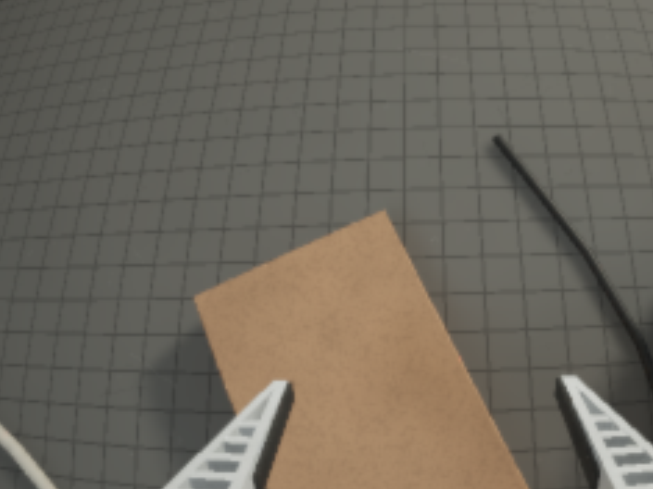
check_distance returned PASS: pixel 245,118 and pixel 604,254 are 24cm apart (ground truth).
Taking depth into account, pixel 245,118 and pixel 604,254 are 24cm apart.
